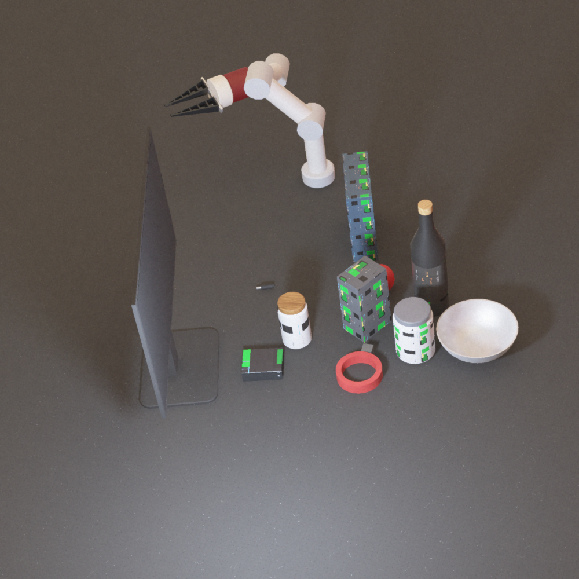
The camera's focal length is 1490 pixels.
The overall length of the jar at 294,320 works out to 0.13m.
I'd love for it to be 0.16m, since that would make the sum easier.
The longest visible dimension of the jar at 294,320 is 0.13m.
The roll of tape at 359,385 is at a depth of 3.17m.
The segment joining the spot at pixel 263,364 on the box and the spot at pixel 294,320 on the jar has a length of 0.12m.
